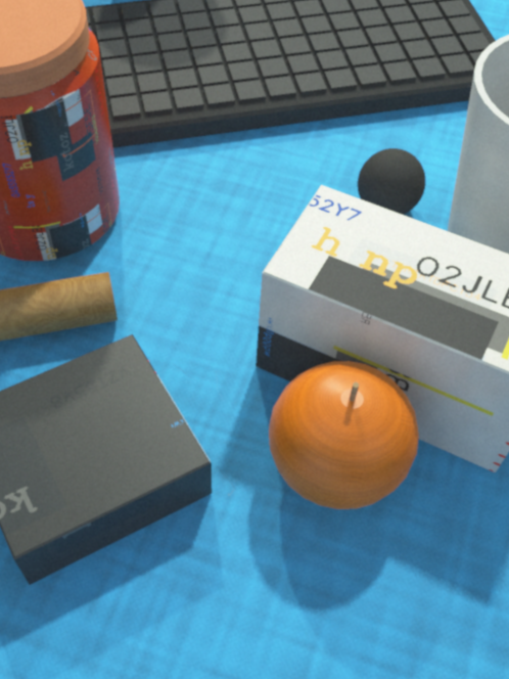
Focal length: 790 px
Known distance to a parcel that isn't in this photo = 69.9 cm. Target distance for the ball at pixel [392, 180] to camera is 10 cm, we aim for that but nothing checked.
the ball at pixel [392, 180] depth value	42.5 cm.
